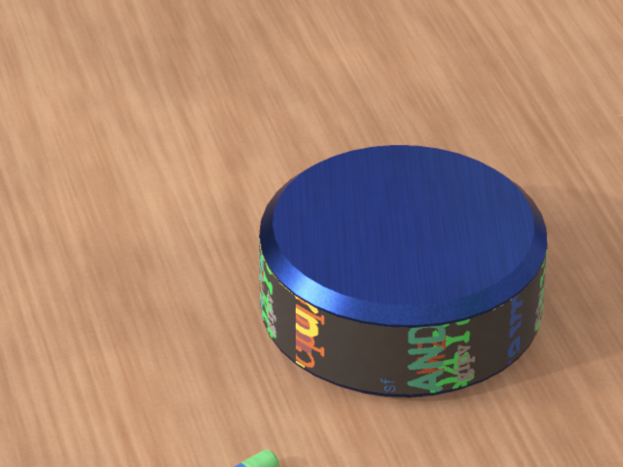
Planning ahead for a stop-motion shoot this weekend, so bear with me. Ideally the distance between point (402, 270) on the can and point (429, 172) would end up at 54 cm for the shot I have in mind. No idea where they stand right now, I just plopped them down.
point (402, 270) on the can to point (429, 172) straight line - 4.8 cm.
